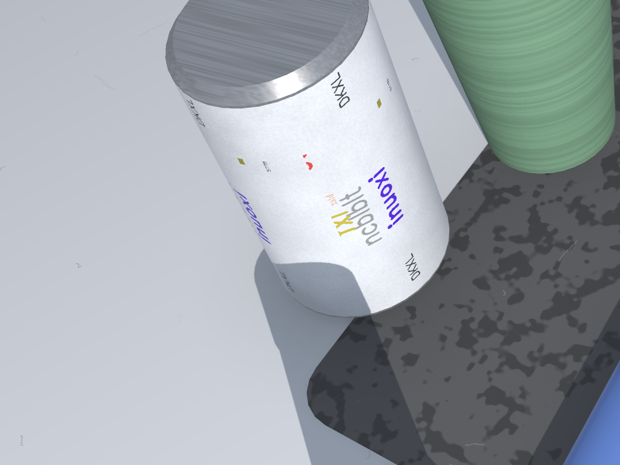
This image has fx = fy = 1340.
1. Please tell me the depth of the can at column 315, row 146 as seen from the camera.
0.41 meters.
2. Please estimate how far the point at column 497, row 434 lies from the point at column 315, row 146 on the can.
0.114 meters.
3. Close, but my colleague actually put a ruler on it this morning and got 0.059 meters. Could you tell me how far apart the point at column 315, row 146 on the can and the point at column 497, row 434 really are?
0.059 meters.
